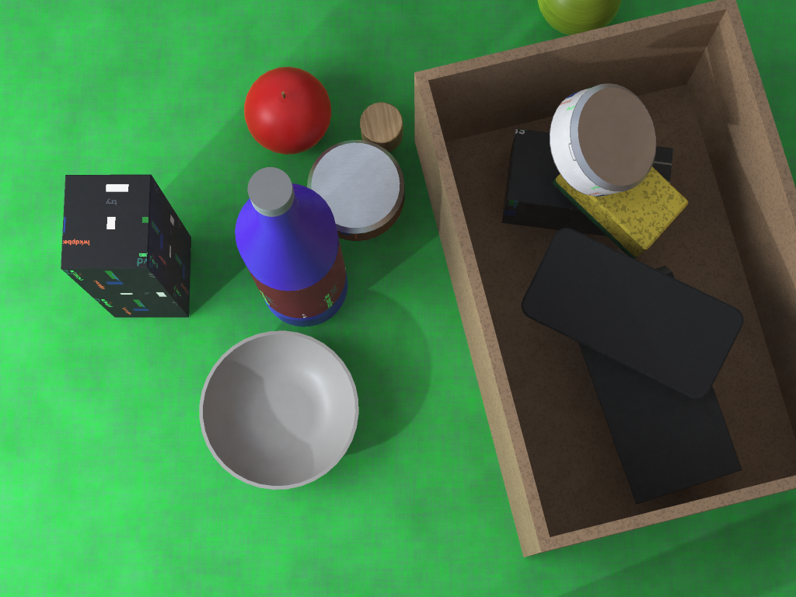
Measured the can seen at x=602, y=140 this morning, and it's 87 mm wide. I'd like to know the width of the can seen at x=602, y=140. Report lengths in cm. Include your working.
Real size: about 8.7 cm (given)
Answer: 8.7 cm
